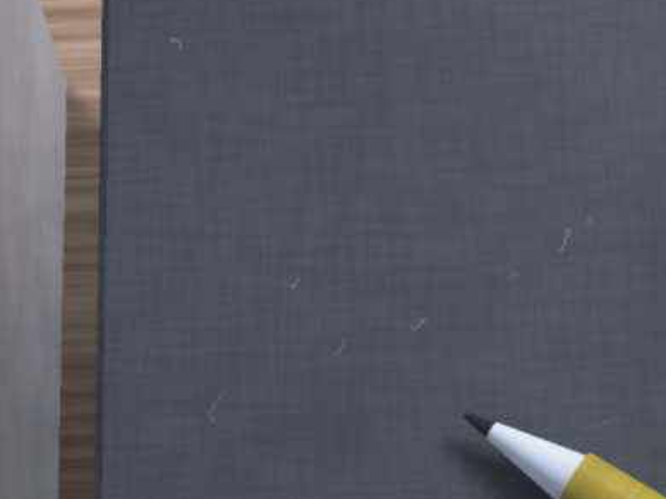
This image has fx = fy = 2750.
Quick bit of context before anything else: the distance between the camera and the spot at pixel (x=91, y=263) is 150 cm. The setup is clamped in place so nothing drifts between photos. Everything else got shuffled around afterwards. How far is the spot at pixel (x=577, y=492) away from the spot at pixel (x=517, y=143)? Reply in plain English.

From the spot at pixel (x=577, y=492) to the spot at pixel (x=517, y=143) it is 8.5 cm.

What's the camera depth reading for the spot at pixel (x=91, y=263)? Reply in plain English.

The spot at pixel (x=91, y=263) sits 150 cm from the camera.

